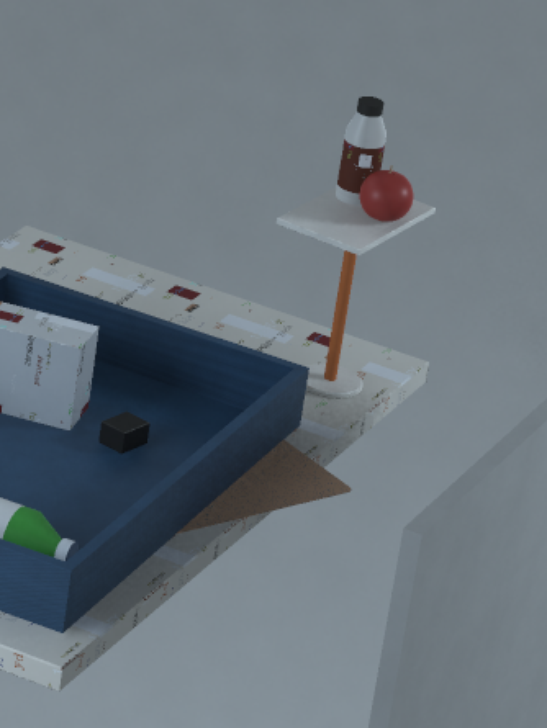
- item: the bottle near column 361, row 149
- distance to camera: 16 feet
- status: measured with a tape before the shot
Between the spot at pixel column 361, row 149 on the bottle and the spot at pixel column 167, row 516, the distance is 2 feet.
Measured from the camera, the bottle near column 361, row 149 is 16 feet away.
